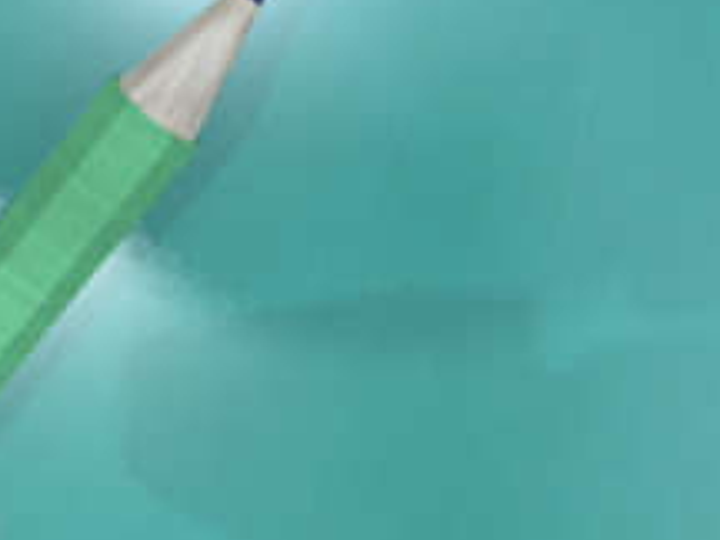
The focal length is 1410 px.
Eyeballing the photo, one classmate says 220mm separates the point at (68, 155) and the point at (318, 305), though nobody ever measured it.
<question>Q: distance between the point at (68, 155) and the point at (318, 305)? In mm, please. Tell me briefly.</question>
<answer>Around 32mm.</answer>
